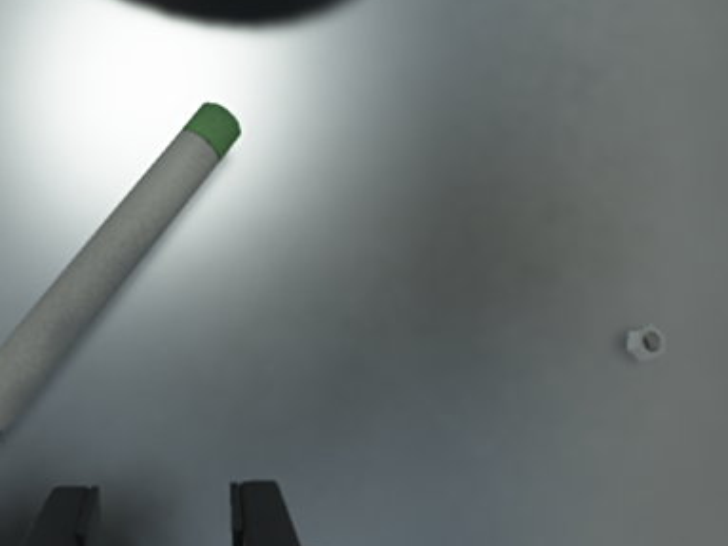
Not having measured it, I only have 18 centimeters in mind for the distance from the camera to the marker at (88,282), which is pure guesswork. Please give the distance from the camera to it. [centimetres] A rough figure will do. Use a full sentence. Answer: Measured from the camera, the marker at (88,282) is 22 centimeters away.
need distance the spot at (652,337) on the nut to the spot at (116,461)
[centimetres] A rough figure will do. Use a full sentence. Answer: Between the spot at (652,337) on the nut and the spot at (116,461), the distance is 17 centimeters.
